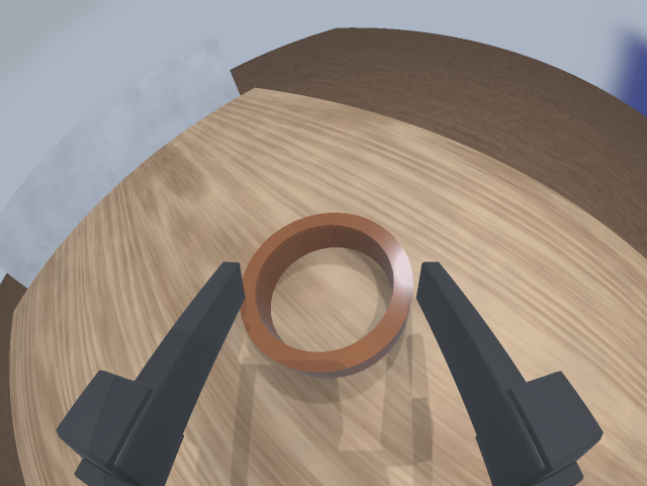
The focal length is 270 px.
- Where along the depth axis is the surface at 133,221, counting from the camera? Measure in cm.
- 25.9 cm
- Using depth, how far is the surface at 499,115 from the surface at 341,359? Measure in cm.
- 210.2 cm
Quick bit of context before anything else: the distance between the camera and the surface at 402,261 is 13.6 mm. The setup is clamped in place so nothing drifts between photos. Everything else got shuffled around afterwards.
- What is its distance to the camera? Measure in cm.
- 13.6 mm can't be right. It looks like about 13.6 cm.
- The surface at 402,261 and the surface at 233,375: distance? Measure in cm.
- 11.9 cm
